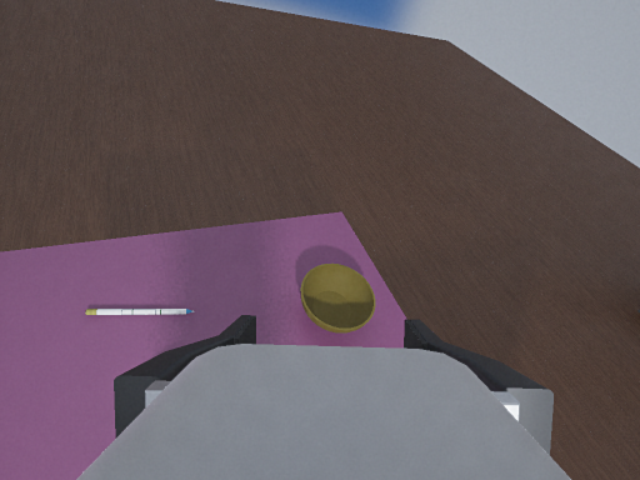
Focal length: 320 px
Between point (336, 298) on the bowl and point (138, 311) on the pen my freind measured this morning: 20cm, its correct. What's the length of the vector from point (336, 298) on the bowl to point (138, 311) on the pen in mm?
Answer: 200
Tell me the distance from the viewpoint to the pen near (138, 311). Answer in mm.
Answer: 302
